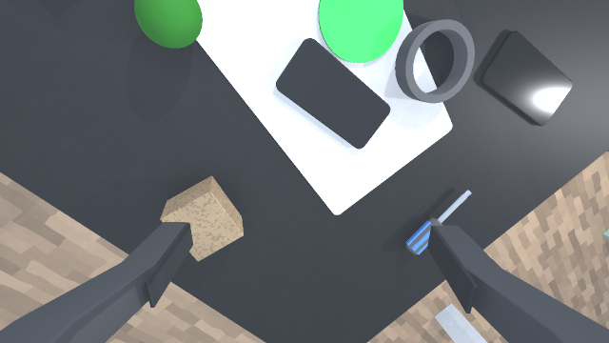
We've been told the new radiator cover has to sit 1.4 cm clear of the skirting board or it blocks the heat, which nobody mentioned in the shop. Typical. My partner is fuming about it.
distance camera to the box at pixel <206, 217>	33.1 cm
